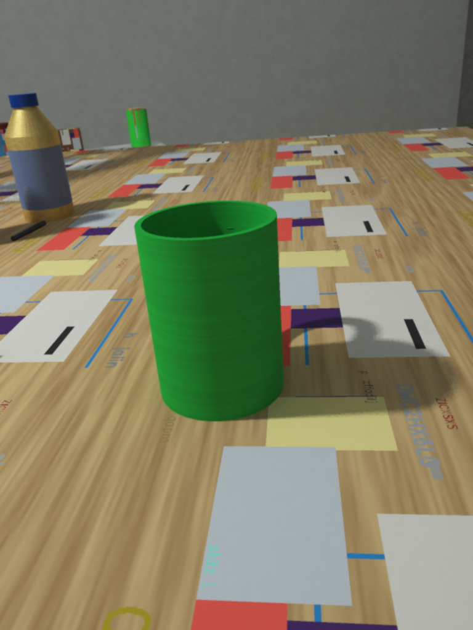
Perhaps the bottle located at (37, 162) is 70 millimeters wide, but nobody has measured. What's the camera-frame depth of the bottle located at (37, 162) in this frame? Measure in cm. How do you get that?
Real span ≈ 5.8 cm
Edge pixels: (10, 163), (61, 150)
Apparent span = √((61 − 10)² + (163 − 150)²) = 53 px
Focal length ≈ 530 px
Distance = focal length × real span ÷ apparent span = 530 × 5.8 ÷ 53 = 58.0 cm
